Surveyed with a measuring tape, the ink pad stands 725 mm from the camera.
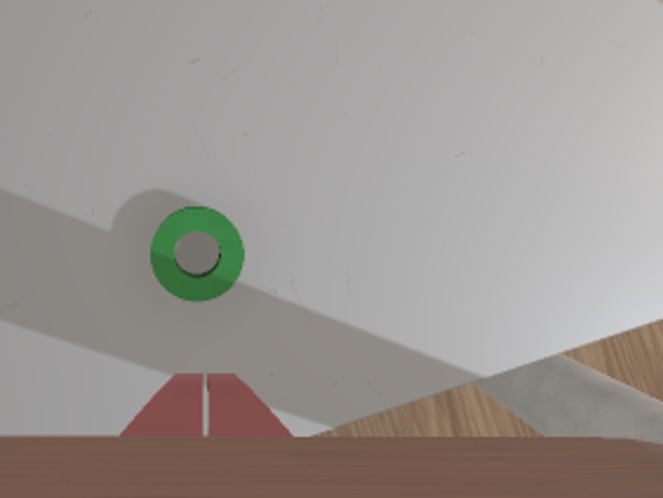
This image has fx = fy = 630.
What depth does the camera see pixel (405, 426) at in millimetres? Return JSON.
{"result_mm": 1338}
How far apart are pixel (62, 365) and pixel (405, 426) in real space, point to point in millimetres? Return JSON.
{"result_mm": 995}
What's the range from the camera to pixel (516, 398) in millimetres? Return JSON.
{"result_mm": 801}
